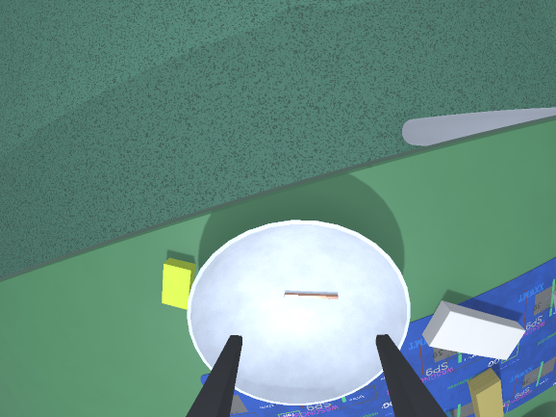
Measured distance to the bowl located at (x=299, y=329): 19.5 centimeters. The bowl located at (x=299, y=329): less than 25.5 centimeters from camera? Yes.
